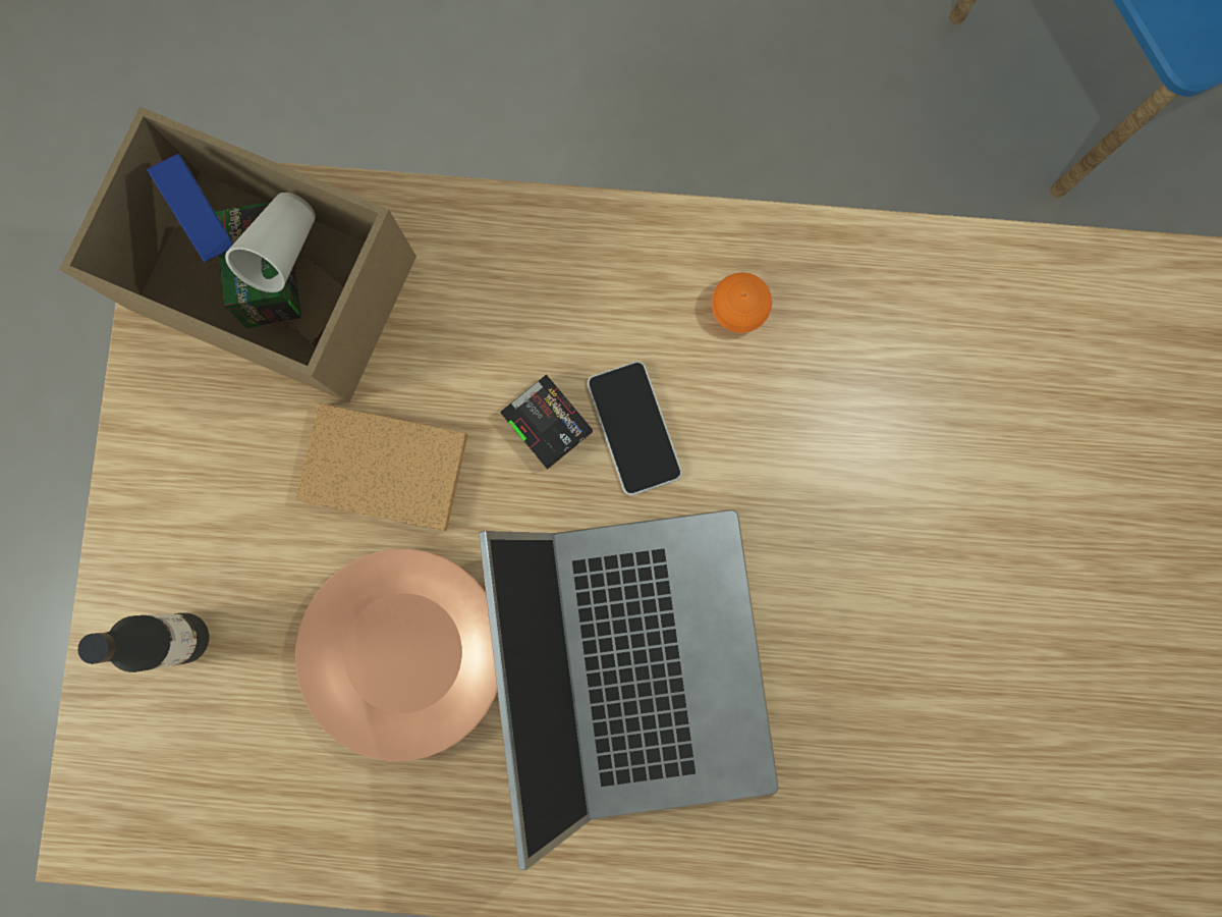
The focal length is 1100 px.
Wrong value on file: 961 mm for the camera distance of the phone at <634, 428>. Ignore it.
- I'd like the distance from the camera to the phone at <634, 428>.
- 1331 mm
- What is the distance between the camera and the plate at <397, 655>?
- 1304 mm
